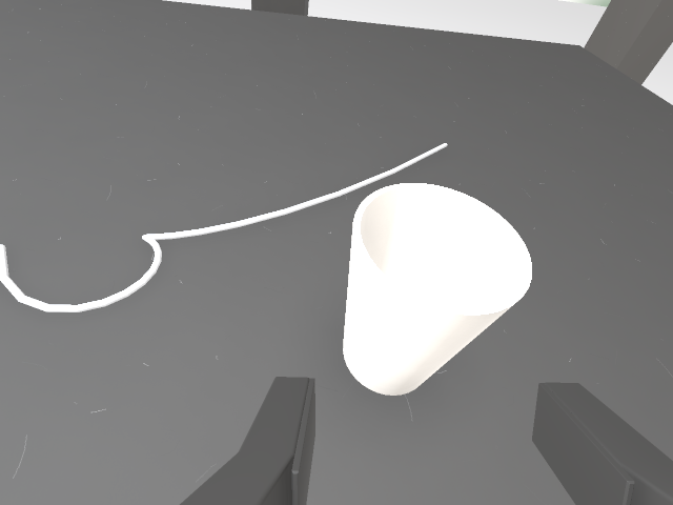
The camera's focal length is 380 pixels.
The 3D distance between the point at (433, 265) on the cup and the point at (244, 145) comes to 22.6cm.
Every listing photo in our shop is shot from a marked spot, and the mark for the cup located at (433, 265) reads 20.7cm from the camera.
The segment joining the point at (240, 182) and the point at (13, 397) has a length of 19.8cm.
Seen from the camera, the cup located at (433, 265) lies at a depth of 20.7cm.
